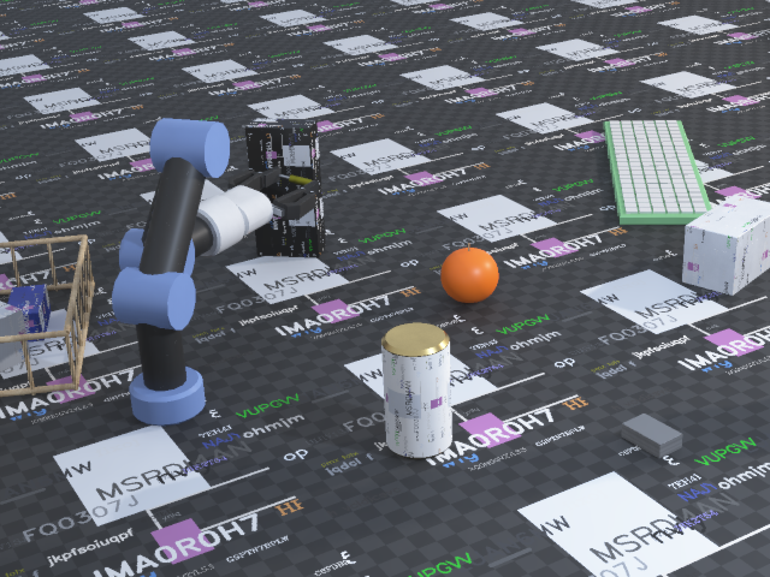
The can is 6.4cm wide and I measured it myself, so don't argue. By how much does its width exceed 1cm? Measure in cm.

5.4cm.

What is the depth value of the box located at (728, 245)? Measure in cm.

Around 150.1cm.

